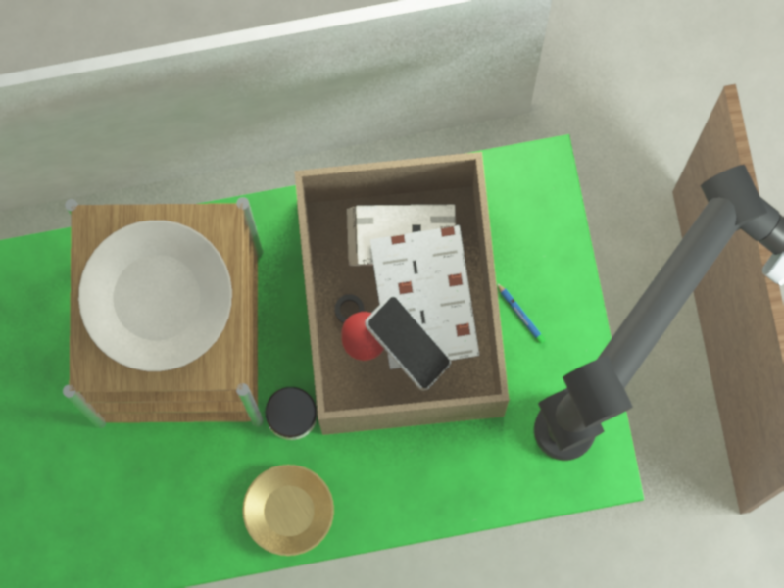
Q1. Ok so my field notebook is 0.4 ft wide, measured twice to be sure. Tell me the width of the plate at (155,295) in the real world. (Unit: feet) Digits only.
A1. 0.7

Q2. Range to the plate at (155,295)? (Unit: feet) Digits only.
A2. 13.2

